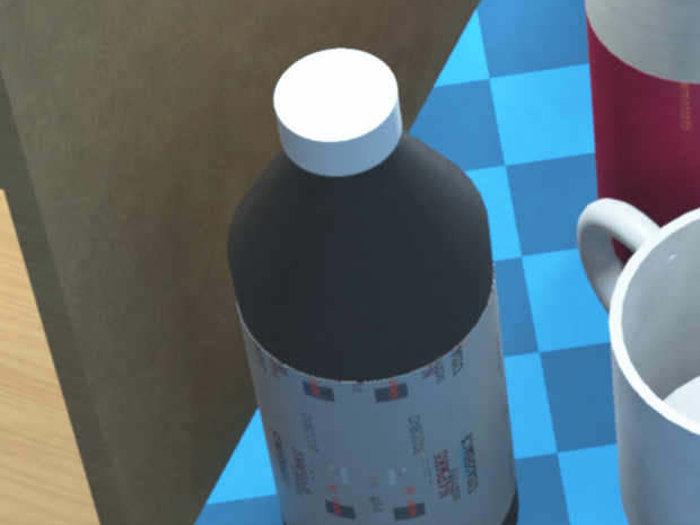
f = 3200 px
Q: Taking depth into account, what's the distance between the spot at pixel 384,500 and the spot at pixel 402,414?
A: 3.7 centimetres
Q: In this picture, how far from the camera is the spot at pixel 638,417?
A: 84.9 centimetres
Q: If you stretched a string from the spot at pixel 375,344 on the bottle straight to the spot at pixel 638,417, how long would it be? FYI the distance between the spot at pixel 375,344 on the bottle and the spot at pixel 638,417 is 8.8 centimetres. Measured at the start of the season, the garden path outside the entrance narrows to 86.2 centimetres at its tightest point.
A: 8.8 centimetres
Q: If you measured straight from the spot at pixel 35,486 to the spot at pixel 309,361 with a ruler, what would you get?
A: 14.5 centimetres
